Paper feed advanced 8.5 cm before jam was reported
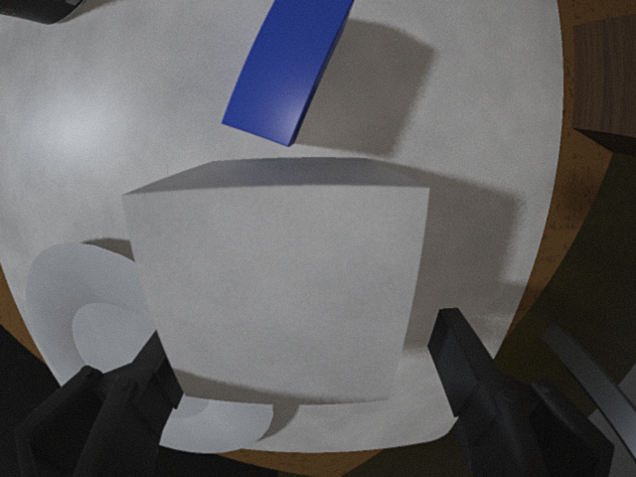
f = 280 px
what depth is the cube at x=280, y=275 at Approximately 5.6 cm.
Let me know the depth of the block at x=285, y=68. Approximately 6.8 cm.
